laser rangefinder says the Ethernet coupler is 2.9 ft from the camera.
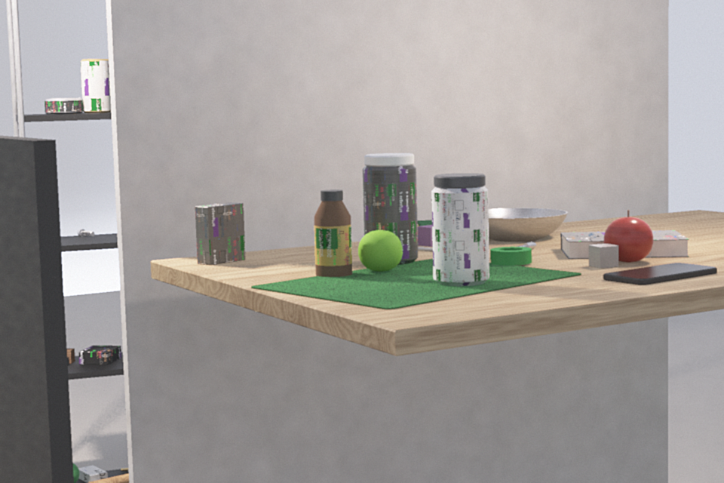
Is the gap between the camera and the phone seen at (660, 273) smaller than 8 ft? yes
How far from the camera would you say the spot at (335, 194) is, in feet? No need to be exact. 6
